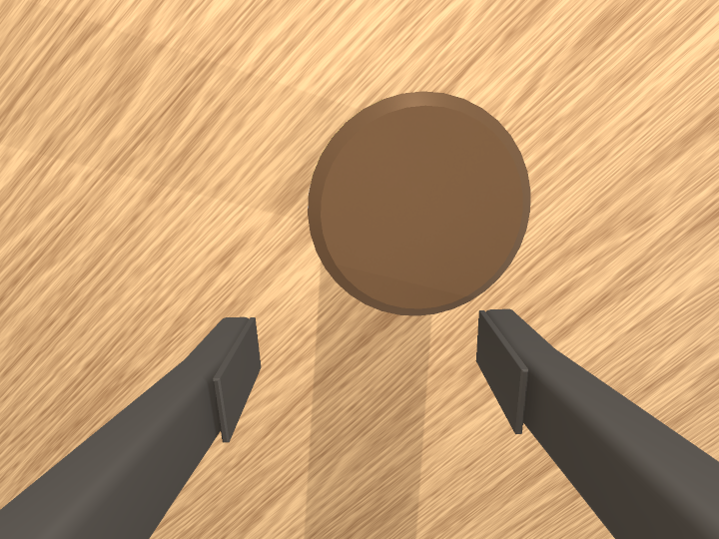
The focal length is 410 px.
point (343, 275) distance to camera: 12.2 cm
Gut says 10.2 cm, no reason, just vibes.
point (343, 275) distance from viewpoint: 12.2 cm
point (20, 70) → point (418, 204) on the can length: 23 cm
